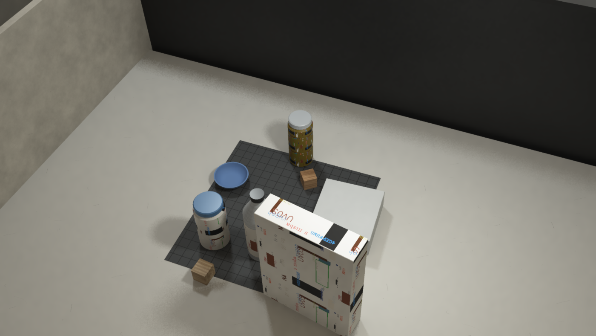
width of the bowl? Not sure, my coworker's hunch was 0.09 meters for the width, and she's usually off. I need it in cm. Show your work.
Depth: about 156.5 cm
Endpoints: (213, 175), (248, 175)
Span in pixels = 248 - 213 = 35 px
Focal length: about 630 px
Real span = depth * span in pixels / focal length = 156.5 * 35 / 630 = 8.7 cm
